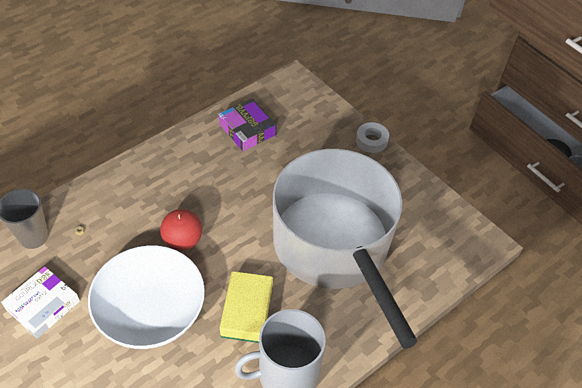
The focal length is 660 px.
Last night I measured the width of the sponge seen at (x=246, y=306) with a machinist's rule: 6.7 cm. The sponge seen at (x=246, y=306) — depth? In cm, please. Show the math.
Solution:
True span: about 6.7 cm (from the question)
Endpoints: (224, 303), (268, 310)
Apparent span = sqrt((268 - 224)^2 + (310 - 303)^2) = 45 px
Distance from the camera = focal length * true span / apparent span = 660 * 6.7 / 45 = 98.3 cm
